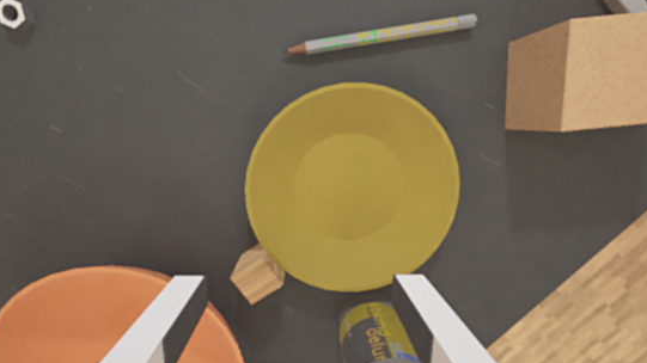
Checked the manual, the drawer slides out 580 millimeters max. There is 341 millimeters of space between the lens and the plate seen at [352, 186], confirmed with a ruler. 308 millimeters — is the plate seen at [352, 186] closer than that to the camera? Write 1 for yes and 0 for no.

0

